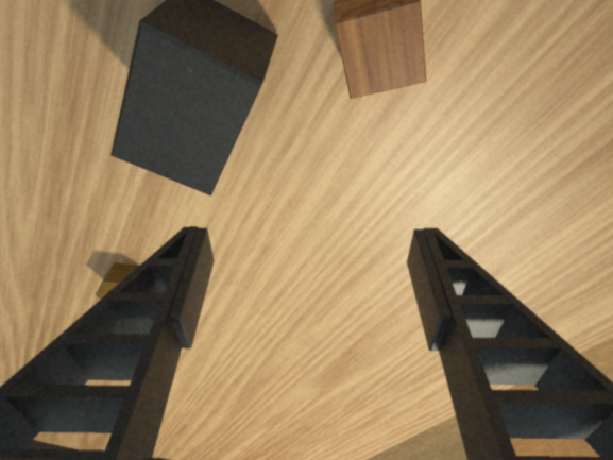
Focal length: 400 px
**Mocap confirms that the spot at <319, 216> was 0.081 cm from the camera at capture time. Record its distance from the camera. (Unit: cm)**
It looks closer to 23.8 cm, so I'd double-check that 0.081 cm.

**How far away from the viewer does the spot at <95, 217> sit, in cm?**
24.8 cm

